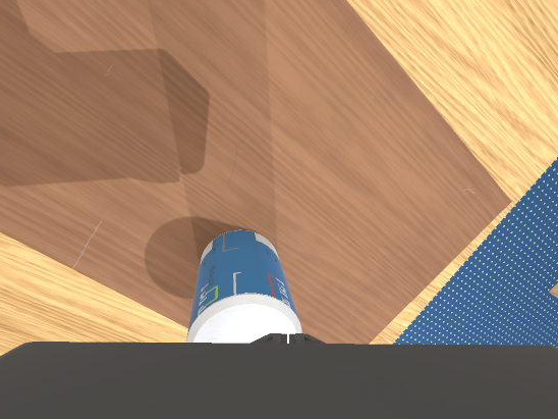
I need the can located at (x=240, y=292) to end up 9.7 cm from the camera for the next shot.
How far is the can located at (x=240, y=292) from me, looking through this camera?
Around 18.6 cm.

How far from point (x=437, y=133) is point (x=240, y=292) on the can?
23 cm or so.

